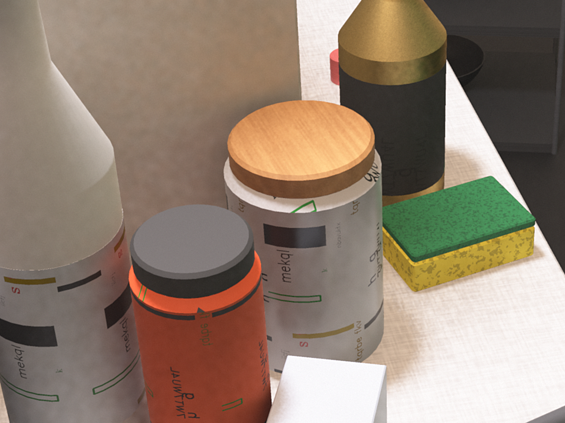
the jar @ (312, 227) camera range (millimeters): 737
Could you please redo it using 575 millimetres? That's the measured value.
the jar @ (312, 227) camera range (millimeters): 575
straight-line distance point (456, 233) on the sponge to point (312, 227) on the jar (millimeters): 121
